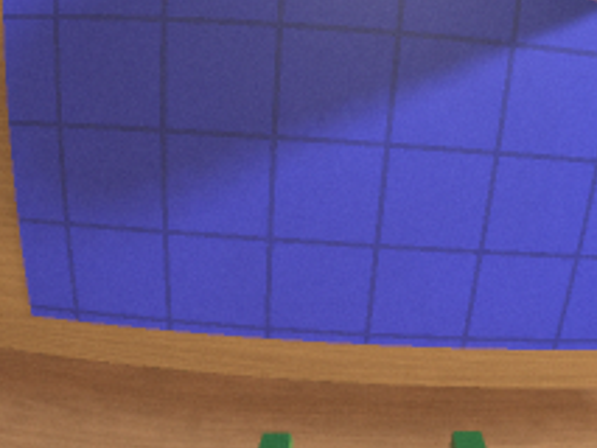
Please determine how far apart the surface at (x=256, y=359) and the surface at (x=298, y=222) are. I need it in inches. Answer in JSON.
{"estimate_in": 2.6}
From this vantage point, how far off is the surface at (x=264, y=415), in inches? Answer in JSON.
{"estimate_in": 28.5}
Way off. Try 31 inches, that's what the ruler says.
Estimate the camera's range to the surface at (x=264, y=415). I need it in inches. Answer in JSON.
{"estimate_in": 31}
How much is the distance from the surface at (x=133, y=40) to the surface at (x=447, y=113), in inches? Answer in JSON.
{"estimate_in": 4.8}
